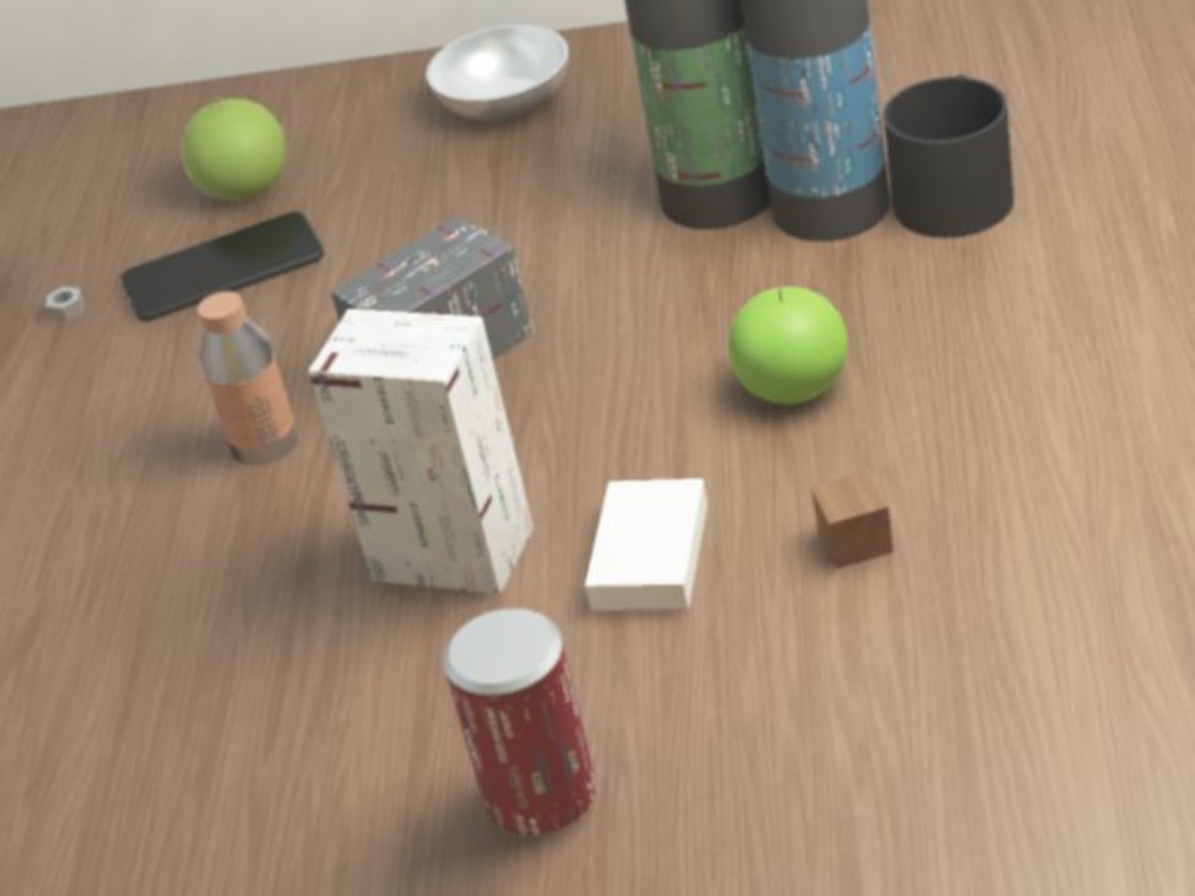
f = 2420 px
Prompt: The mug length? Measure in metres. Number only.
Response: 0.12

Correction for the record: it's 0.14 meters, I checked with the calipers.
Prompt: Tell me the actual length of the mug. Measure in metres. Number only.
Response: 0.14

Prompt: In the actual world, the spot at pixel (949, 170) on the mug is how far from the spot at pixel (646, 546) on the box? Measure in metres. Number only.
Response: 0.46

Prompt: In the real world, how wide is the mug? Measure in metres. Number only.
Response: 0.1

